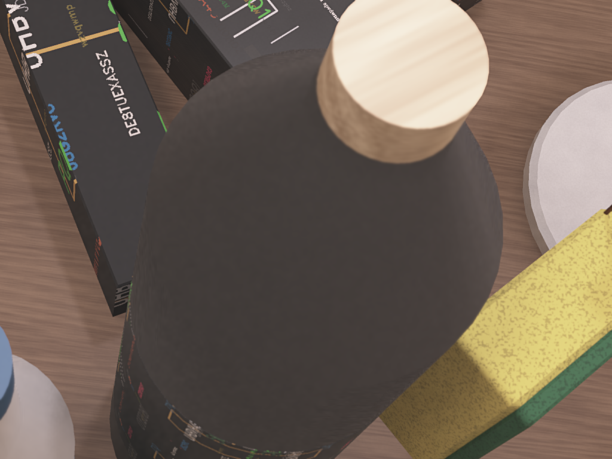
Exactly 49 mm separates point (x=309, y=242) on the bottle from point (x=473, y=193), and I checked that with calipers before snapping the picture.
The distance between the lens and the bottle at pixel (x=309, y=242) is 327 mm.
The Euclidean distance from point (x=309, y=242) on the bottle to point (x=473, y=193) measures 49 mm.
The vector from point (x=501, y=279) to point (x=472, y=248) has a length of 343 mm.
